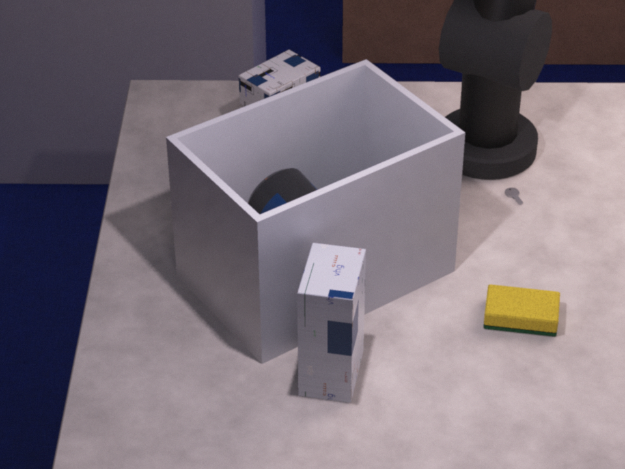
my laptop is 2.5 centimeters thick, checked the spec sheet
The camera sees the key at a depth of 207 centimeters.
